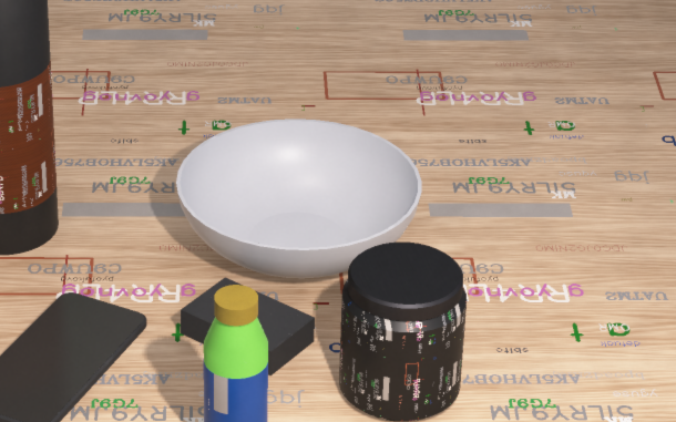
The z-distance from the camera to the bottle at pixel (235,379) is 1.46 m.
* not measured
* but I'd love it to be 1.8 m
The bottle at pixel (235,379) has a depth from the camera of 1.46 m.
